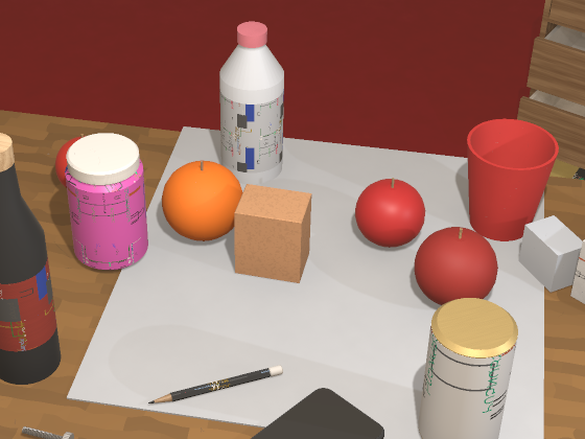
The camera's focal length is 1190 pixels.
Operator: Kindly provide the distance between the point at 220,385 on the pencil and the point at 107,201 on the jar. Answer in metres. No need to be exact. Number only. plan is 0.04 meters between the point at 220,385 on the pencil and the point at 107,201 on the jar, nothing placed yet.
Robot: 0.2
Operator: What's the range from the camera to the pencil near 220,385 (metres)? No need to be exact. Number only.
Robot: 1.02
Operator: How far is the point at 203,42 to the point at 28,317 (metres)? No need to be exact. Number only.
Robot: 2.42
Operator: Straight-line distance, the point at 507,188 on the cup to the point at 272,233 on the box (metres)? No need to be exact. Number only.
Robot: 0.23
